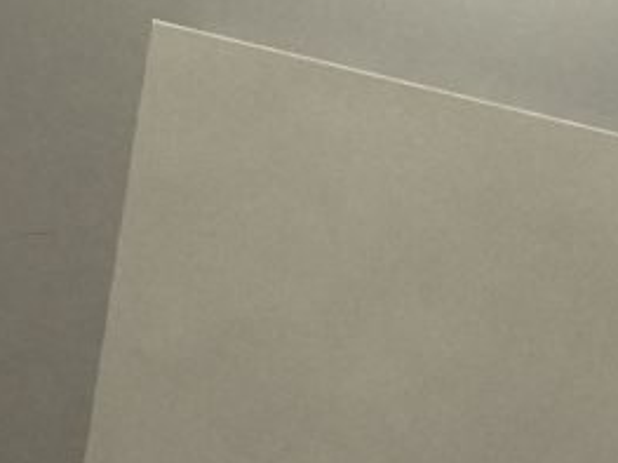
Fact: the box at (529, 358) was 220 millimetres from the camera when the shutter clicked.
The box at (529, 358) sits 220 millimetres from the camera.
